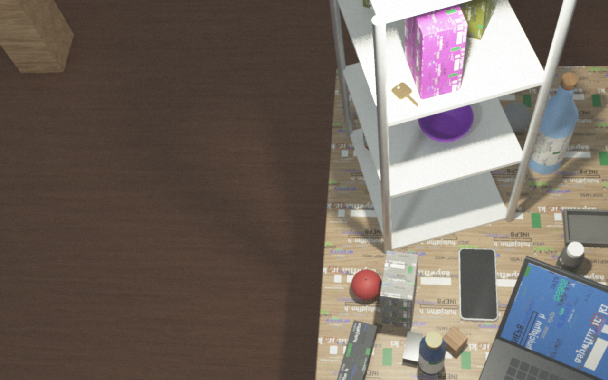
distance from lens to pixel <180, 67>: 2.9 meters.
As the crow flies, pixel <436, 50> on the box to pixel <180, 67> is 1.982 meters.
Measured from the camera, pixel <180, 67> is 2.9 meters away.
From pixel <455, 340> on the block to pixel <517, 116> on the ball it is 0.507 meters.
